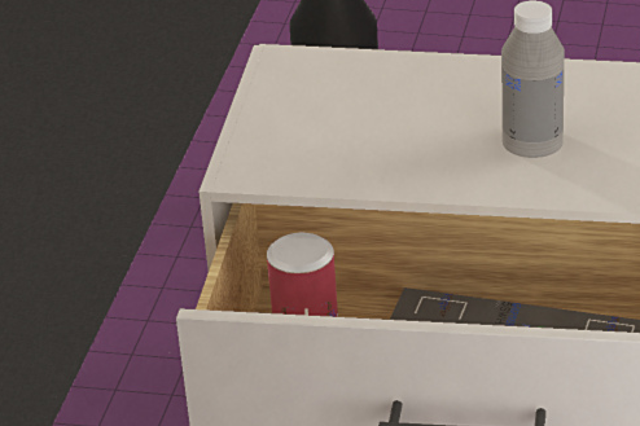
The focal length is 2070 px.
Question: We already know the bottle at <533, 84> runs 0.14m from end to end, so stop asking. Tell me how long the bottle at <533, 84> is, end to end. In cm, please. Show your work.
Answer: Physical size = 14.0 cm (given)
Answer: 14.0 cm
